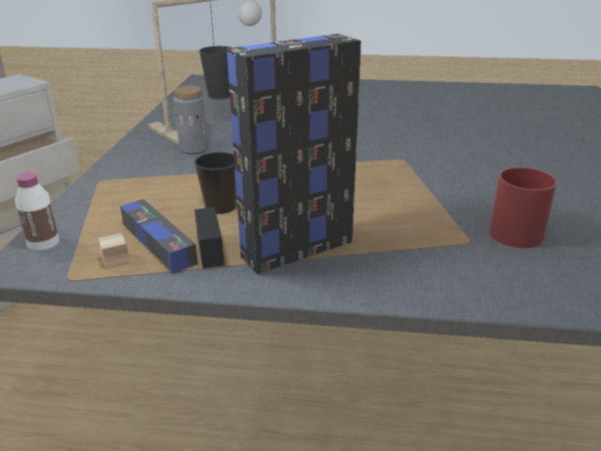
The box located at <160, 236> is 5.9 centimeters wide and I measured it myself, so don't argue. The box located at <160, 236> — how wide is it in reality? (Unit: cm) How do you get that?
True size ~ 5.9 cm (as stated)
Answer: 5.9 cm
